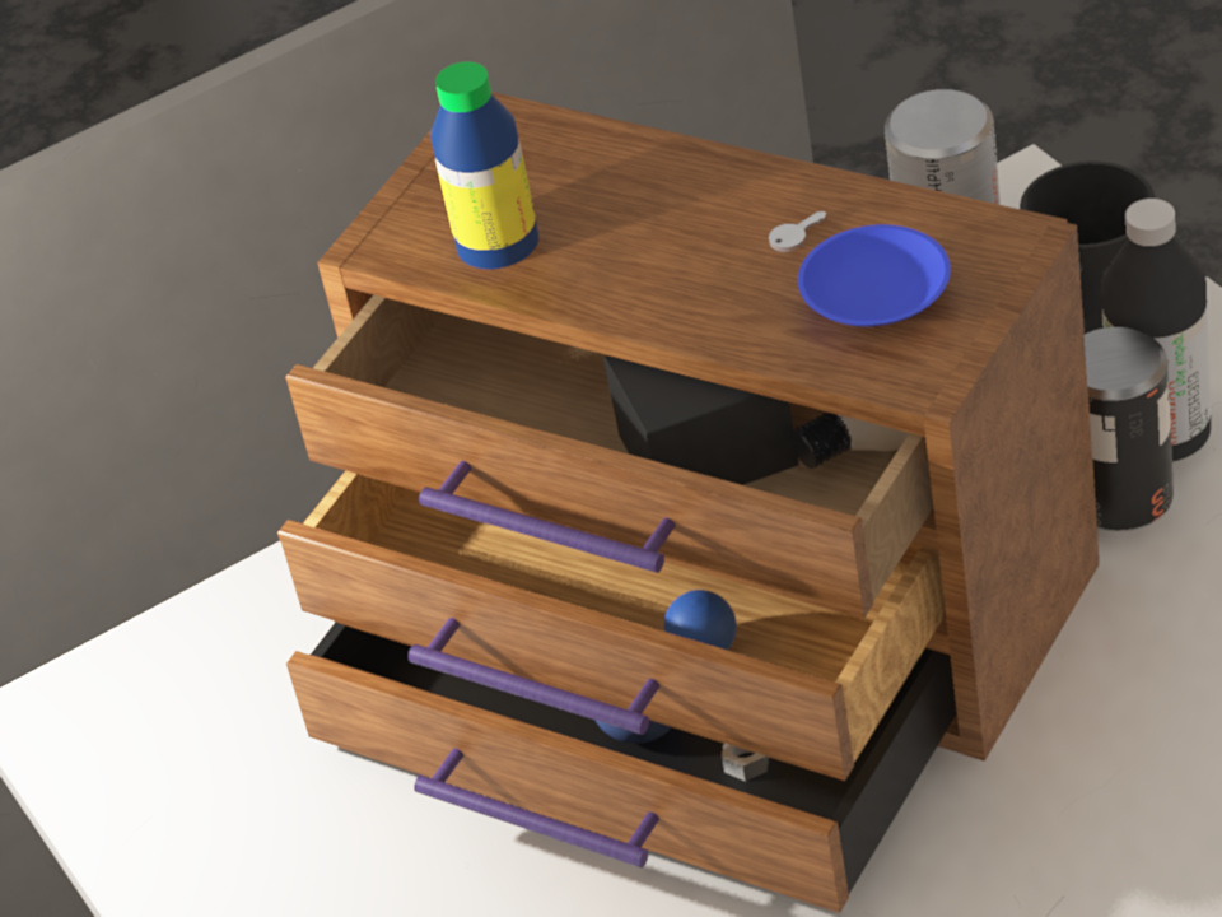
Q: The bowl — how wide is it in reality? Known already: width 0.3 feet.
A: 0.3 feet
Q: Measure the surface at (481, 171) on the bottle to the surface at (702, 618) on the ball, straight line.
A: Roughly 1 foot
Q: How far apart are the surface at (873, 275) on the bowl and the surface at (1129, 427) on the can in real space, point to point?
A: Roughly 0.9 feet
